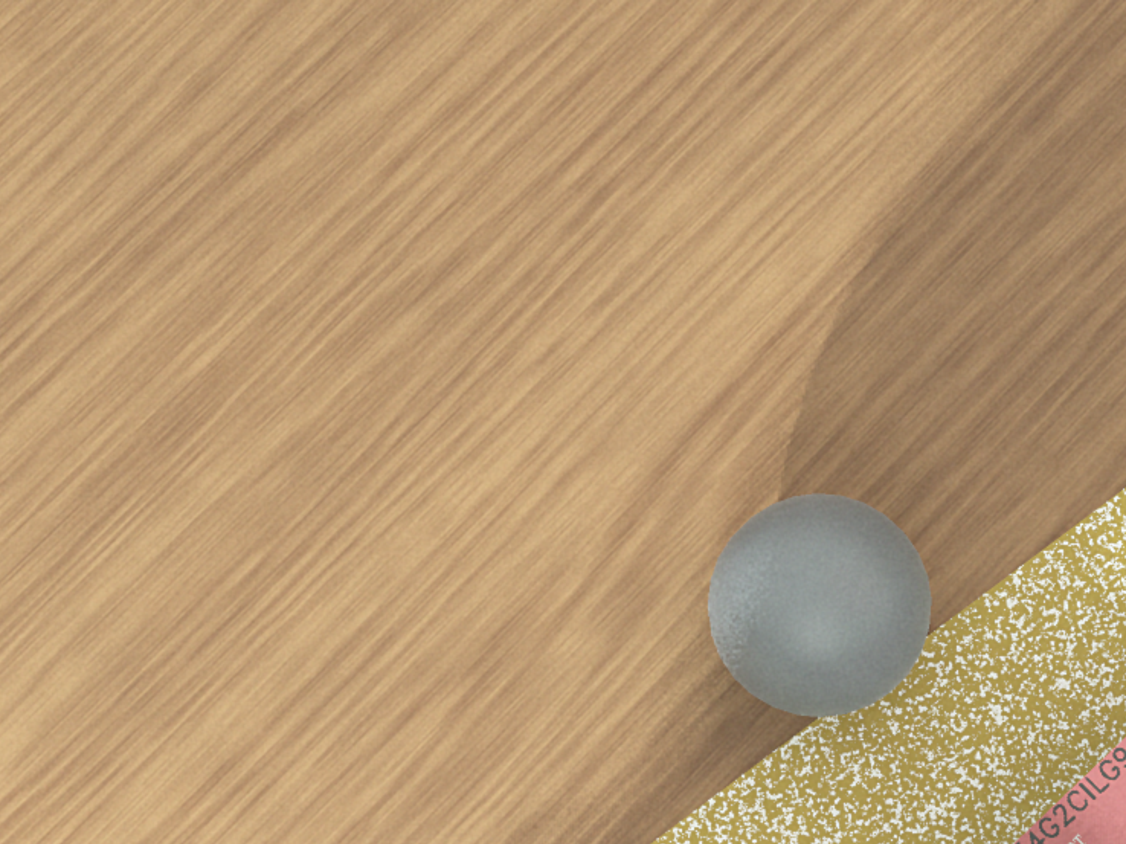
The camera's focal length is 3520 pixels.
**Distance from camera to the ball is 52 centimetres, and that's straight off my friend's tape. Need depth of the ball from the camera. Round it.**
52 centimetres.

